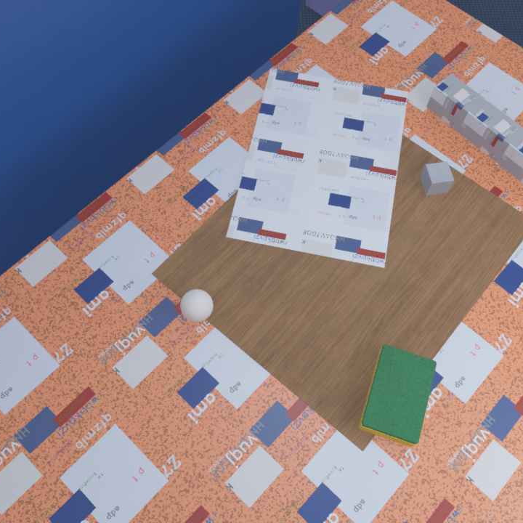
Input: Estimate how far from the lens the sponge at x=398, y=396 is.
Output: 700 mm.
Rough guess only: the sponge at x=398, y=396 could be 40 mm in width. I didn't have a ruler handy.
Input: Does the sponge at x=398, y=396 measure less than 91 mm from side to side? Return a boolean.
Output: True
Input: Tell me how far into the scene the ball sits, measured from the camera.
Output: 731 mm.
